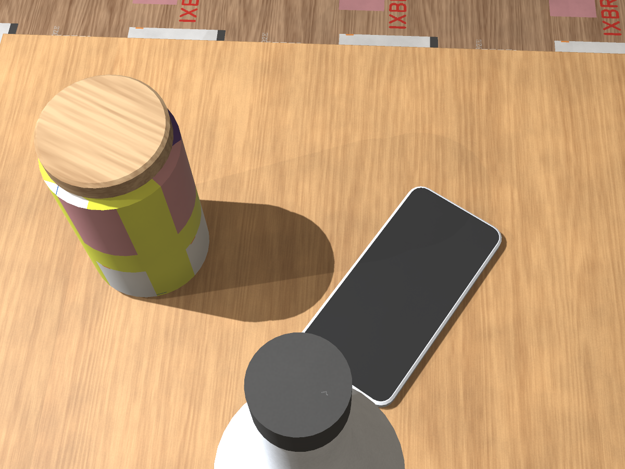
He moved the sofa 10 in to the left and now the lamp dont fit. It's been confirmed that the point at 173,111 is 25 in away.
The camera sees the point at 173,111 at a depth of 25 in.
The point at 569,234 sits 23 in from the camera.
